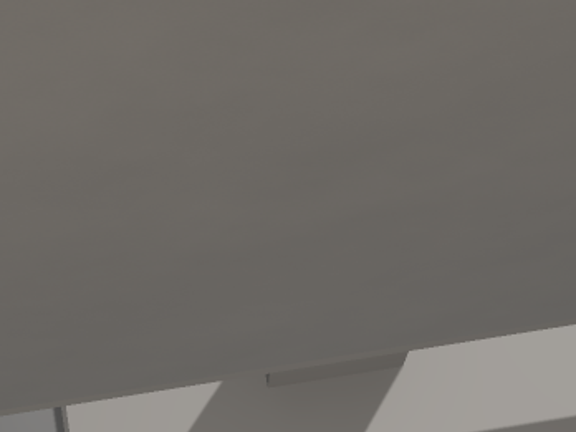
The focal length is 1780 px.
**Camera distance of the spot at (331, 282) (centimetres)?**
Looks like 55.2 cm.

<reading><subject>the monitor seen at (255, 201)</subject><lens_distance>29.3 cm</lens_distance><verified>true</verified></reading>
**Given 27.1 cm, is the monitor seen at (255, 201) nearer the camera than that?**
No.

